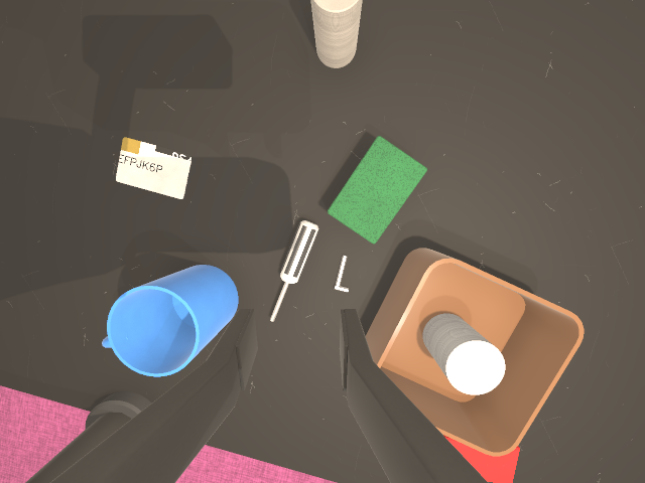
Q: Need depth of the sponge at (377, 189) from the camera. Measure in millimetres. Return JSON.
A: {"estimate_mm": 274}
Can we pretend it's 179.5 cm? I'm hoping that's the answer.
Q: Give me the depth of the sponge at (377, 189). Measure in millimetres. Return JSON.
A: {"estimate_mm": 274}
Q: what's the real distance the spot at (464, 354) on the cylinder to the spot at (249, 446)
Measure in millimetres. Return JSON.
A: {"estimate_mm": 301}
